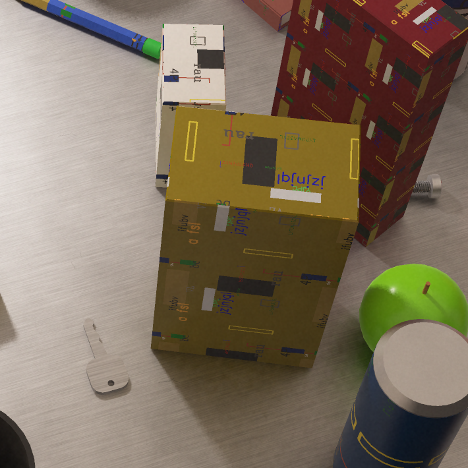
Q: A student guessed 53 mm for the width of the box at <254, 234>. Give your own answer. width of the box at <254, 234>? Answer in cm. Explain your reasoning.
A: Distance from the camera ≈ 69.9 cm
Endpoints: (163, 228), (350, 248)
Span in the image = √((350 - 163)² + (248 - 228)²) = 188 px
Focal length ≈ 1370 px
True span = distance from the camera · span in the image / focal length = 69.9 · 188 / 1370 = 9.6 cm
